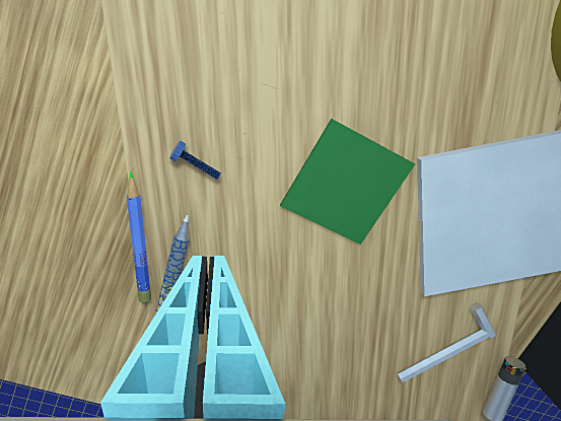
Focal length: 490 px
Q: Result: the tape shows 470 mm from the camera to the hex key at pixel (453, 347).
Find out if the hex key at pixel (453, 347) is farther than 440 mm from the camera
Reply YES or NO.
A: YES
